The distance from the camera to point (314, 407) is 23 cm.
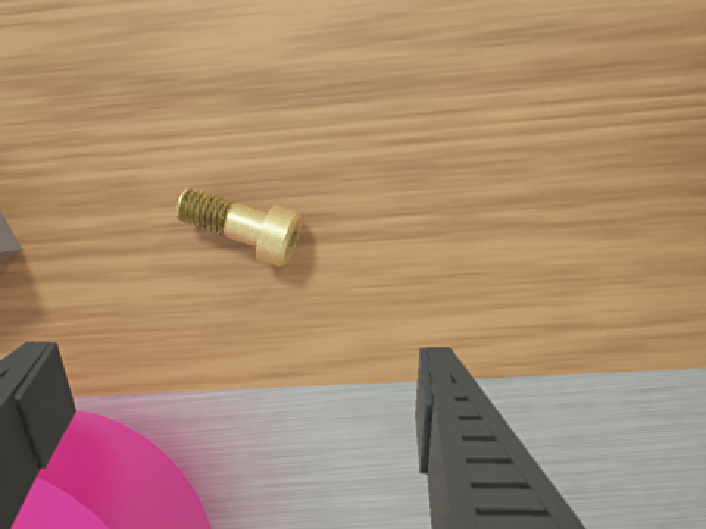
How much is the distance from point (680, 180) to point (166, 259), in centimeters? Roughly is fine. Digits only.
17
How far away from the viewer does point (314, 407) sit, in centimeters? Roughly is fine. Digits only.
23
